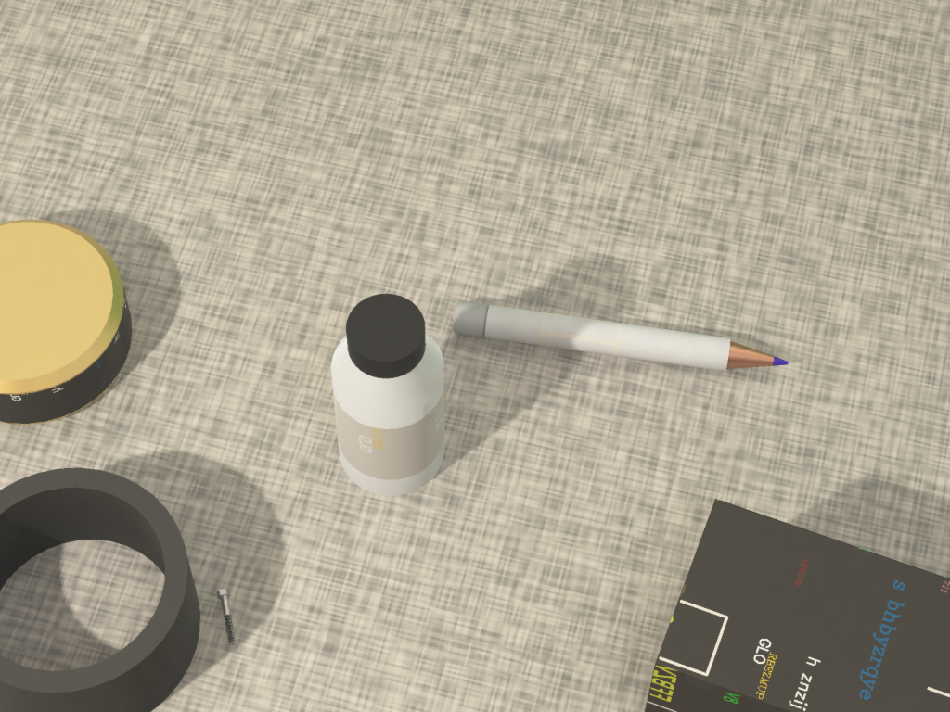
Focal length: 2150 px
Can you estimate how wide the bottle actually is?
4.3 cm
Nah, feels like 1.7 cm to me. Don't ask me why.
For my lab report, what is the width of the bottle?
4.3 cm
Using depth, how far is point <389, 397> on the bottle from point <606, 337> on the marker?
12.7 cm
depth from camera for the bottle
82.3 cm
